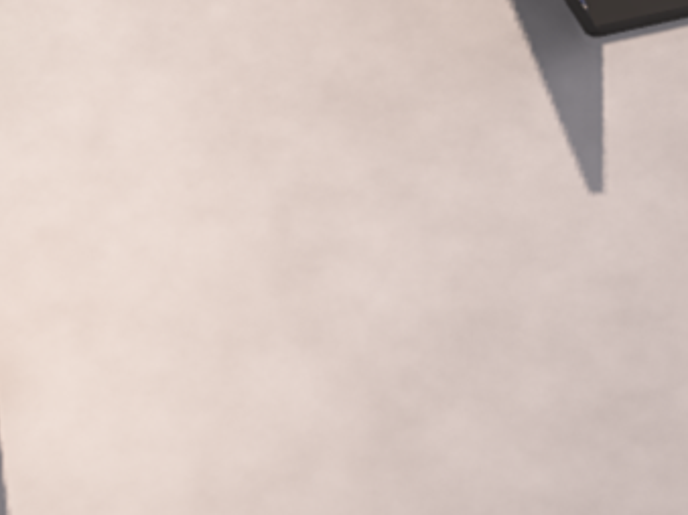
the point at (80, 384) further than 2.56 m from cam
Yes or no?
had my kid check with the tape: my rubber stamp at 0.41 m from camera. No
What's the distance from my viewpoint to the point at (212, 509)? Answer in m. 1.86
